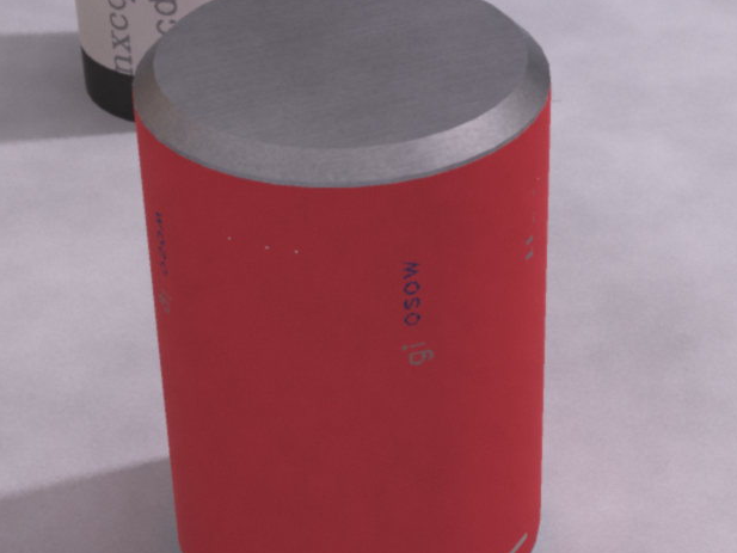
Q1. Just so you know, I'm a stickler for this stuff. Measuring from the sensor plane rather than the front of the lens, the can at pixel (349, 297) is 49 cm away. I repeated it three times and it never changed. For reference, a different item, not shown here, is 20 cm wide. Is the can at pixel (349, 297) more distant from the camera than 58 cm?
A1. no

